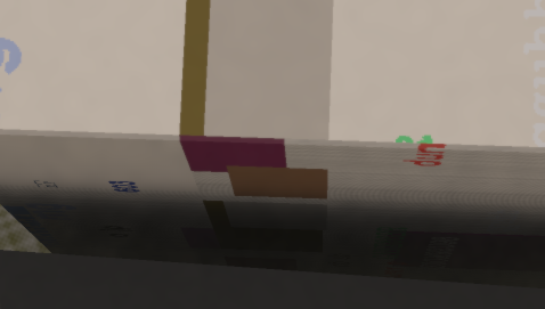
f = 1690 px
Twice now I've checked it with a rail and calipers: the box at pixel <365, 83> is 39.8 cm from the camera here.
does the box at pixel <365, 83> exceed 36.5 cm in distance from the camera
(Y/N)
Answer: Y
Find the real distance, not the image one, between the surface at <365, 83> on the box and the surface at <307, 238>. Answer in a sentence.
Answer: I get 14.4 cm.
